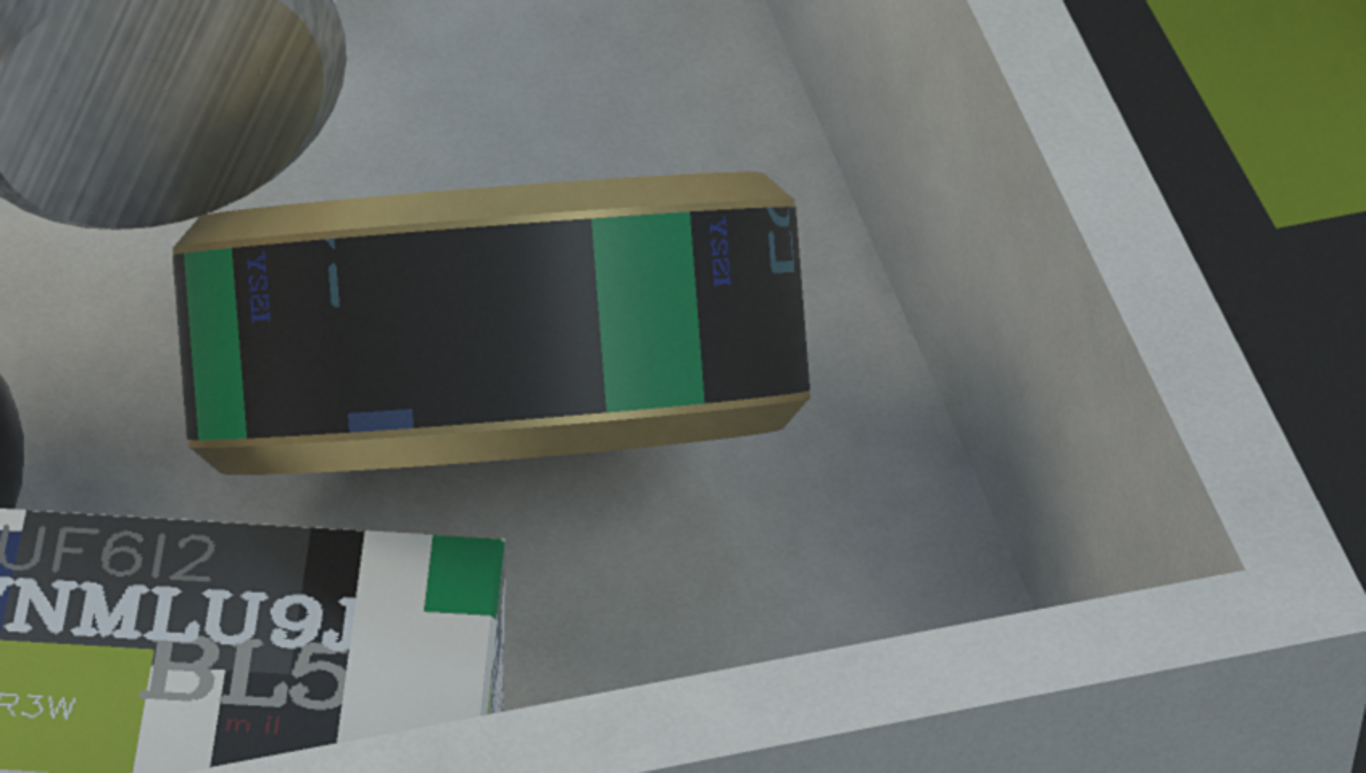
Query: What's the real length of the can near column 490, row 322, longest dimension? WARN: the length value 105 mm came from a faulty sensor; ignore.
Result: about 84 mm
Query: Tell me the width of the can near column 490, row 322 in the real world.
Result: about 35 mm
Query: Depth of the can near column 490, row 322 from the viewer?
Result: about 584 mm
